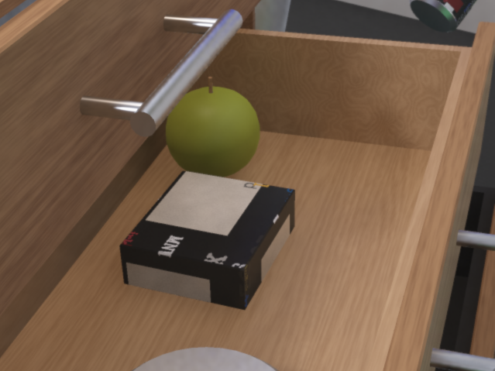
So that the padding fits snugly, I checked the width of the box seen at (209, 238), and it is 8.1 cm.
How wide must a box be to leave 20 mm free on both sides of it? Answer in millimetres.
121 mm
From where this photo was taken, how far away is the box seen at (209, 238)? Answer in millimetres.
roughly 496 mm
